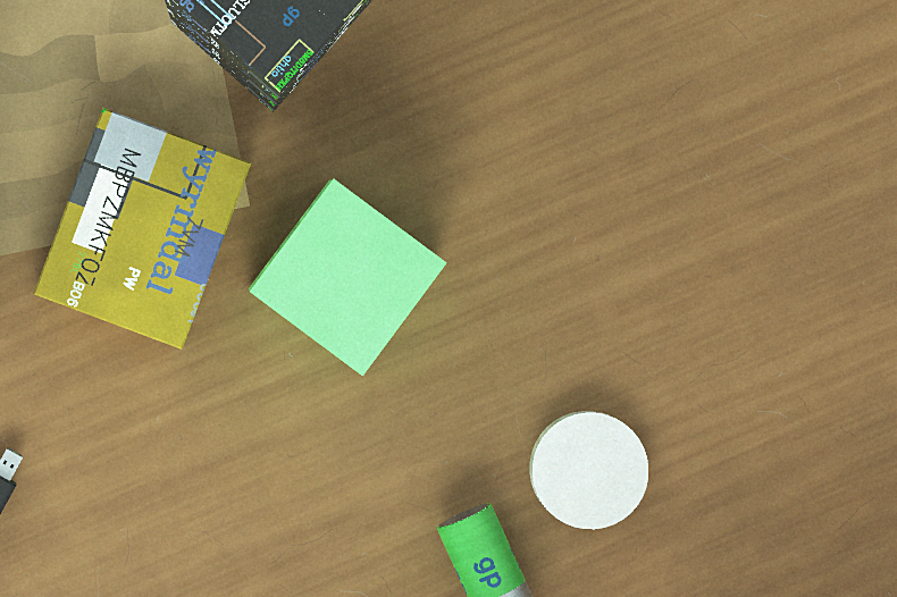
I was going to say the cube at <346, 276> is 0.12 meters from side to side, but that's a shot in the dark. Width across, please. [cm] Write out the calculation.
Depth ≈ 123.6 cm
Endpoints: (290, 234), (404, 319)
Apparent size = sqrt((404 - 290)^2 + (319 - 234)^2) = 142 px
Focal length ≈ 2940 px
Physical size = depth * apparent size / focal length = 123.6 * 142 / 2940 = 6.0 cm
